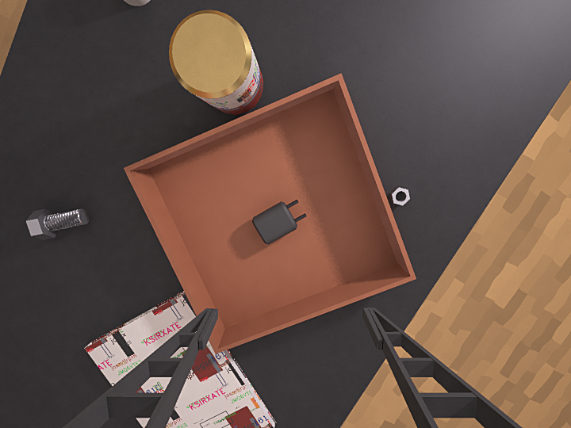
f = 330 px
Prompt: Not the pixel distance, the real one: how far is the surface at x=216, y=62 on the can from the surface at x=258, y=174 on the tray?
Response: I'd say 154 mm.

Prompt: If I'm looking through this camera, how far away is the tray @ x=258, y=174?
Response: 396 mm from the camera.

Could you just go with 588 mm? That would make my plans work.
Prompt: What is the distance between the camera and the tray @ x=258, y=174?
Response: It's roughly 396 mm from the lens.

